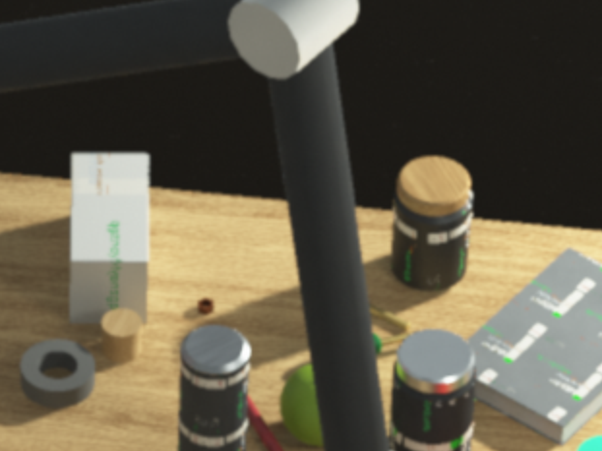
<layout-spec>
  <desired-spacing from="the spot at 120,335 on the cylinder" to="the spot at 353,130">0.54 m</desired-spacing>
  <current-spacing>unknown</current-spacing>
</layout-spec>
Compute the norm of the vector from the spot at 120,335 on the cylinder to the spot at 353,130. 0.62 m.
